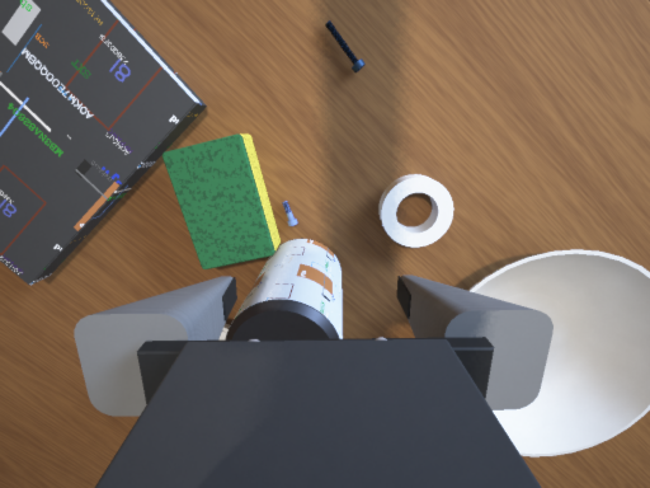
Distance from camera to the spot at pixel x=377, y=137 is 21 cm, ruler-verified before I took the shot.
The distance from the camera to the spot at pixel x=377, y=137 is 21 cm.
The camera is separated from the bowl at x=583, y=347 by 24 cm.
